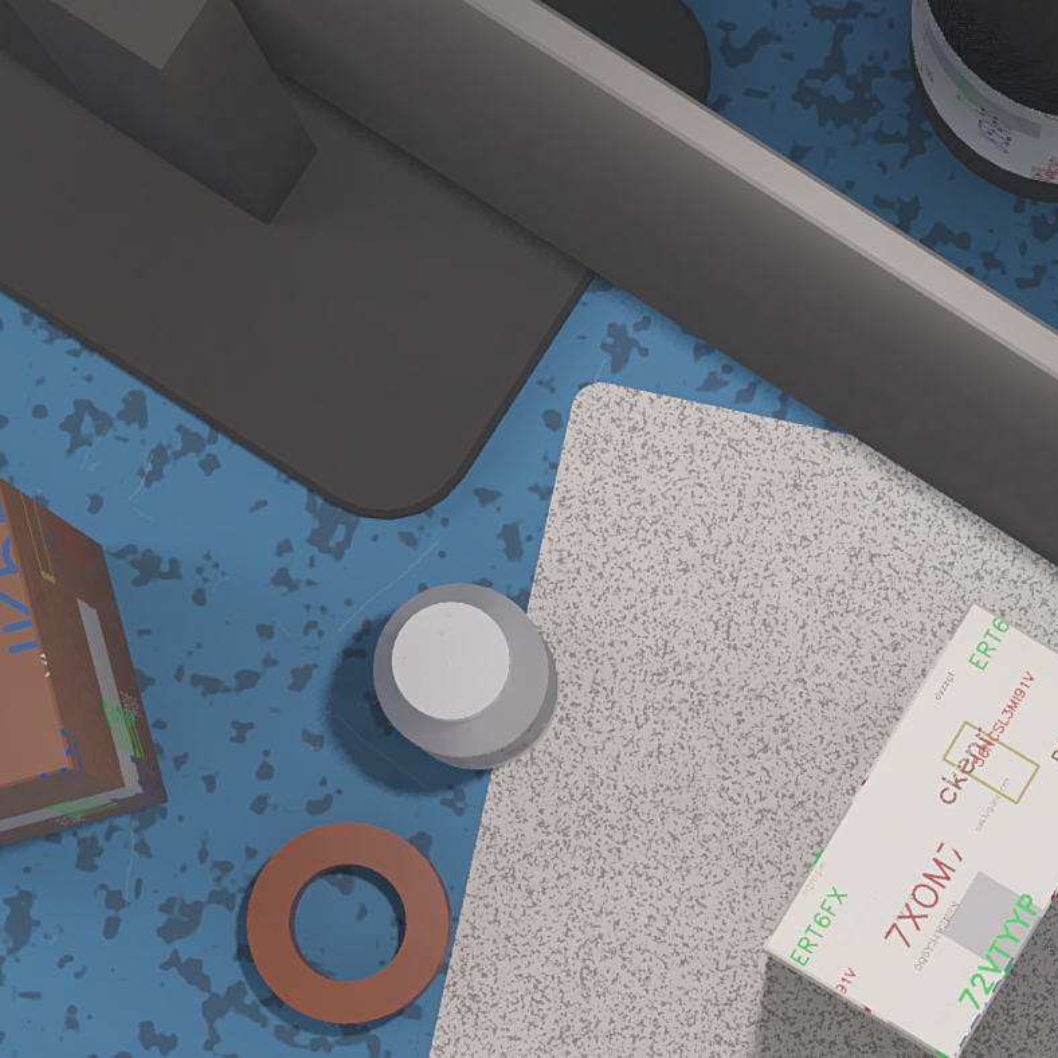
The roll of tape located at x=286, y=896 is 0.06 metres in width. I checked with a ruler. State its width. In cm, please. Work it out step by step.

Physical size = 6.0 cm, as given
There's nothing to calculate: the width is 6.0 cm.
